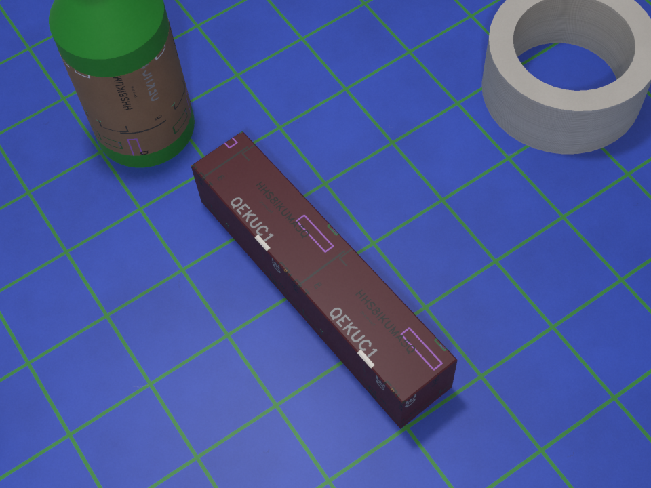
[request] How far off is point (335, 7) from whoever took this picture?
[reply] Approximately 0.728 m.
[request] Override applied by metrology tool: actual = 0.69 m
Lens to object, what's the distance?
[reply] 0.69 m.
